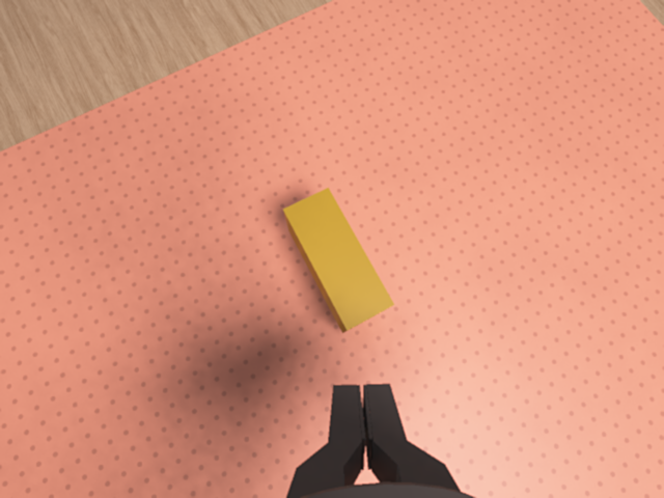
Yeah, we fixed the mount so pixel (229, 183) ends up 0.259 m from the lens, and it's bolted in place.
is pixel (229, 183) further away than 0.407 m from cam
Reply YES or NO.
NO

